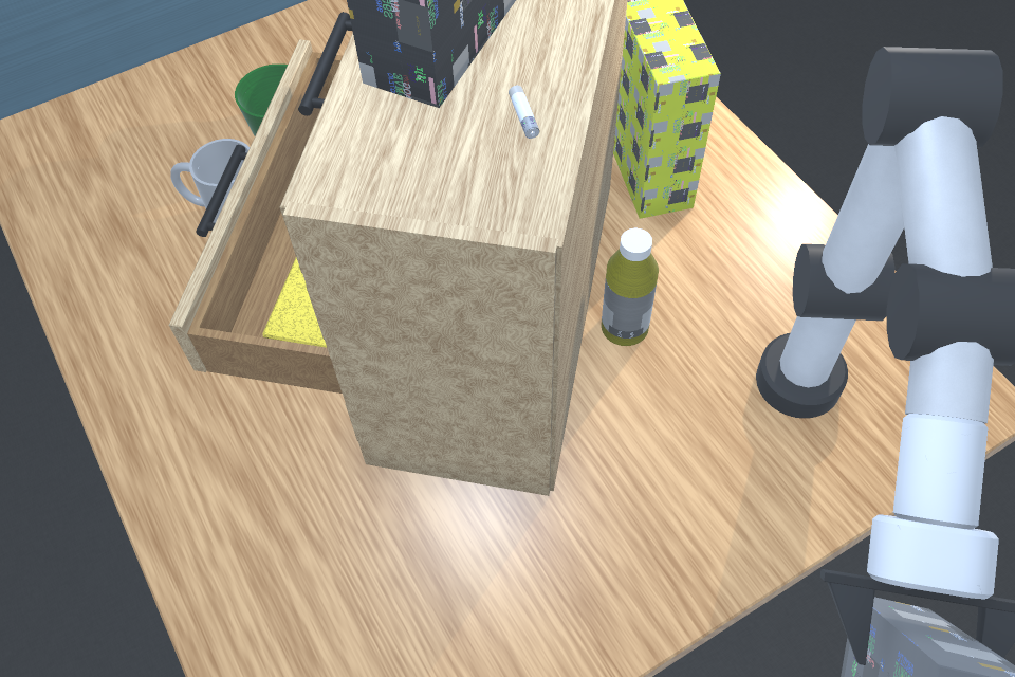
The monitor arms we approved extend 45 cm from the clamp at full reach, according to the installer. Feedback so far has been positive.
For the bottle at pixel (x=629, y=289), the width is 4.8 cm.
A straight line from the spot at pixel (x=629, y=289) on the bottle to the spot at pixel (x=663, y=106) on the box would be 19.2 cm long.
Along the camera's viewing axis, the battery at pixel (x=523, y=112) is 69.1 cm out.
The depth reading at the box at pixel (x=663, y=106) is 99.5 cm.
